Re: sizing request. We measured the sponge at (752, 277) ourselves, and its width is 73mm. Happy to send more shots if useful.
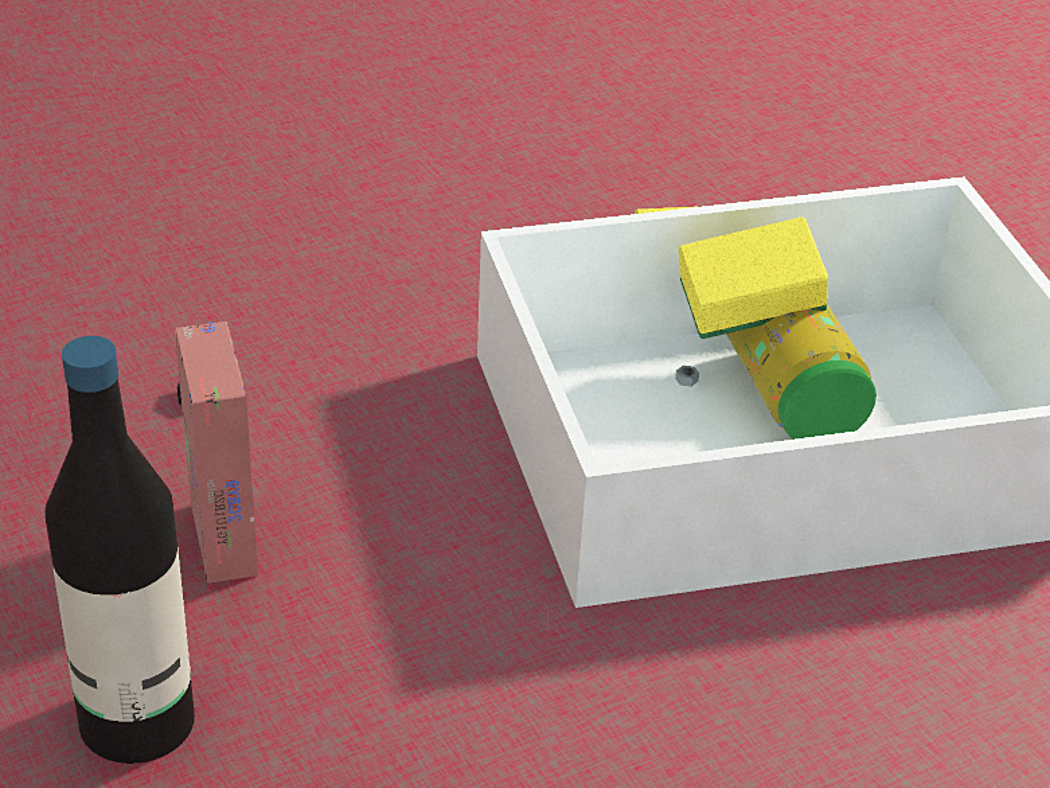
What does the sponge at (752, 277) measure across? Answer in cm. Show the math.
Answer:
True span = 7.3 cm (as stated)
No estimate is needed, so the answer is 7.3 cm.
